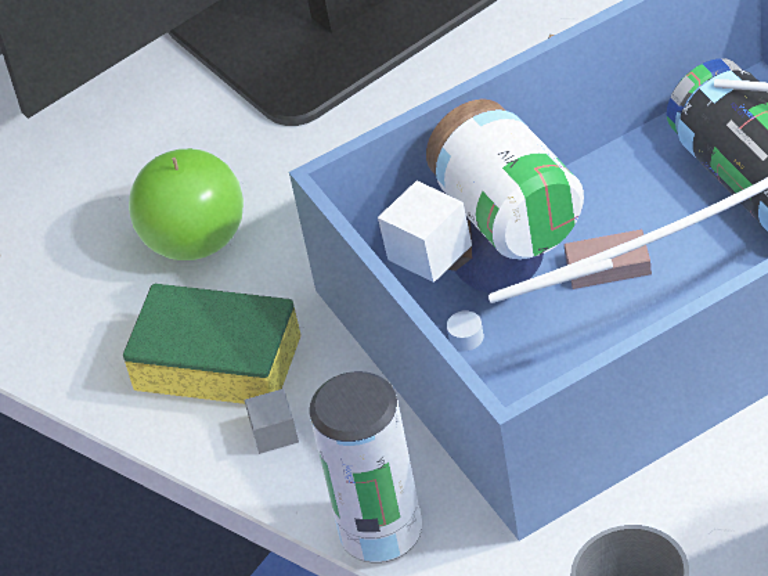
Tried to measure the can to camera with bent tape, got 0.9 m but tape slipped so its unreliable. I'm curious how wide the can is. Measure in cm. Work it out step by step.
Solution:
Depth ≈ 173.2 cm
Endpoints: (325, 476), (409, 456)
Span in pixels = √((409 − 325)² + (476 − 456)²) = 86 px
Focal length ≈ 2850 px
Physical span = depth × span in pixels / focal length = 173.2 × 86 / 2850 = 5.2 cm
